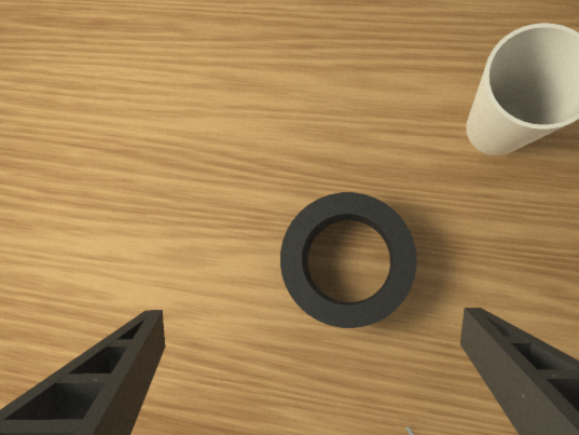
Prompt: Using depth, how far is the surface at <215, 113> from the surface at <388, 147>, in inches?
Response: Around 6.9 inches, point to point.

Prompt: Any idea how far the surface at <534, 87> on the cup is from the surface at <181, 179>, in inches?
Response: Straight line: 13 inches.

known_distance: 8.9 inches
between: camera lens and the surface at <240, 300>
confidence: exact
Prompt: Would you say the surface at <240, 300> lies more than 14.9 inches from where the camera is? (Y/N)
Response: N

